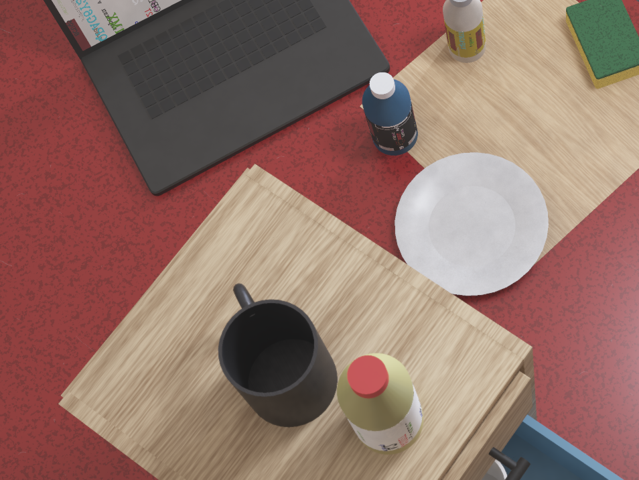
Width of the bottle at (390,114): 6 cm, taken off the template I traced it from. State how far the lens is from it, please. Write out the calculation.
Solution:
True size = 6.0 cm (your figure)
Opposite edges: (366, 119), (412, 108)
Size in pixels = √((412 − 366)² + (119 − 108)²) = 47 px
Focal length ≈ 1370 px
Distance = focal length × true size / size in pixels = 1370 × 6.0 / 47 = 174.9 cm
